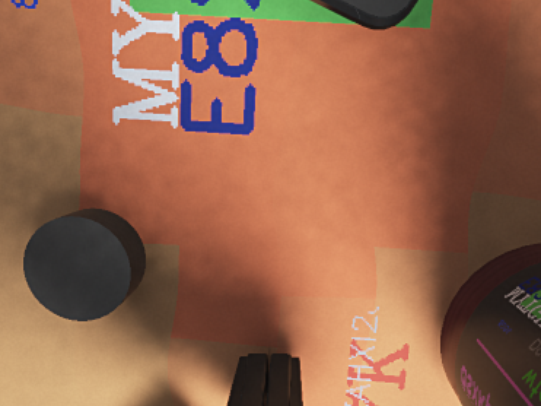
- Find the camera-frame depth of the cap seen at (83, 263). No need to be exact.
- Around 14 centimetres.
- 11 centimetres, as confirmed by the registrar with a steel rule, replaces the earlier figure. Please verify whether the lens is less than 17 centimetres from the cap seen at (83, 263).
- Yes.
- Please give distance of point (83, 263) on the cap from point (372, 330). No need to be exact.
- Around 7 centimetres.
